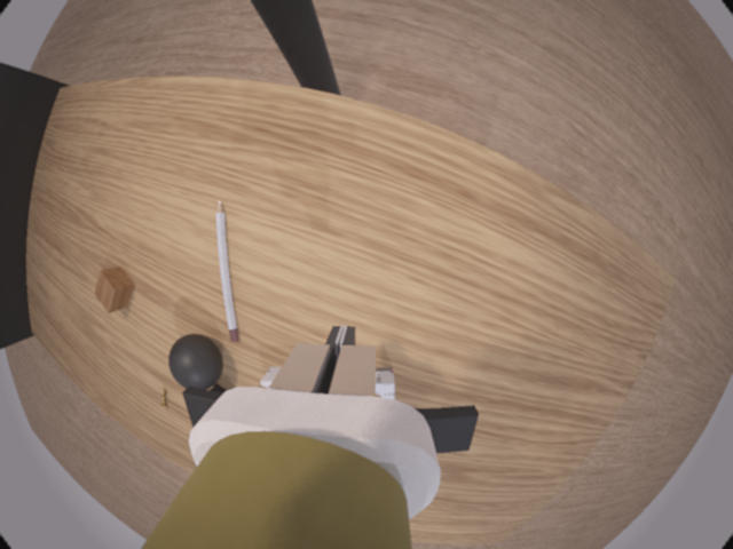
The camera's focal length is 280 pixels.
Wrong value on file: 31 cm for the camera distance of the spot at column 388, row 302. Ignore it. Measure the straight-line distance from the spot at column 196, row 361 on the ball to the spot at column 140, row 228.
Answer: 16.8 cm
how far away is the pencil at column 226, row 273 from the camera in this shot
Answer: 23.2 cm
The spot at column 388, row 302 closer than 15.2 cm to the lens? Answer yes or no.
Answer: no
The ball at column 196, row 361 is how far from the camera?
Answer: 20.4 cm
